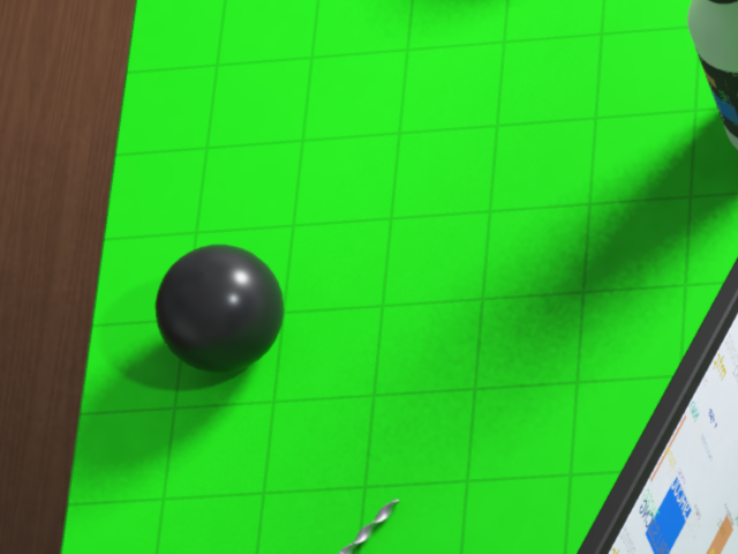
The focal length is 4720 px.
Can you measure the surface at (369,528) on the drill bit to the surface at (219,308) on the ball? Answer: 0.14 meters
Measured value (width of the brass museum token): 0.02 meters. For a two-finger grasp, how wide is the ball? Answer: 0.07 meters
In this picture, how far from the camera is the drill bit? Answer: 2.38 meters
